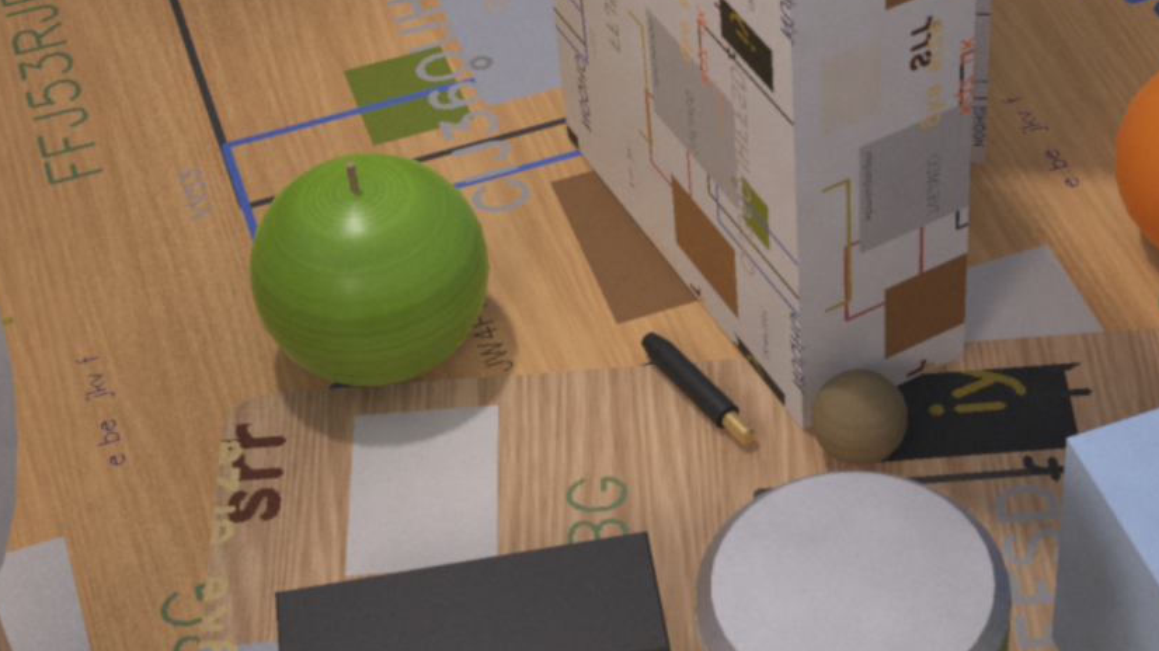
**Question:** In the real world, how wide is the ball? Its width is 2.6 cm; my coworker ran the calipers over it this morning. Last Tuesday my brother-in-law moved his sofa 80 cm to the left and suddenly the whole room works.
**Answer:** 2.6 cm

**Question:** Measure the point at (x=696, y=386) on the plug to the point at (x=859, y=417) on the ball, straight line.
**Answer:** around 5.5 cm

